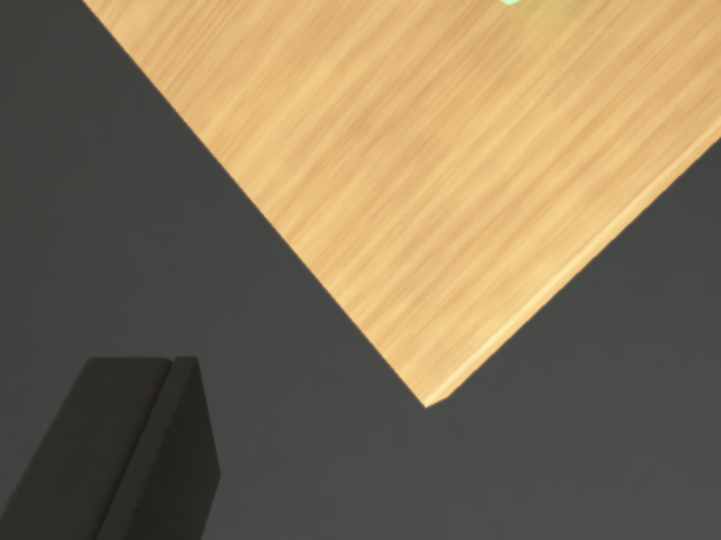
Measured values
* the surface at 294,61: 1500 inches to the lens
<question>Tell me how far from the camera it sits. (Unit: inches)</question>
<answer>Roughly 16.2 inches. The 1500 inches figure must have the wrong number or unit.</answer>
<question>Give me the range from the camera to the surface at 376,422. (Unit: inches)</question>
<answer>50.7 inches</answer>
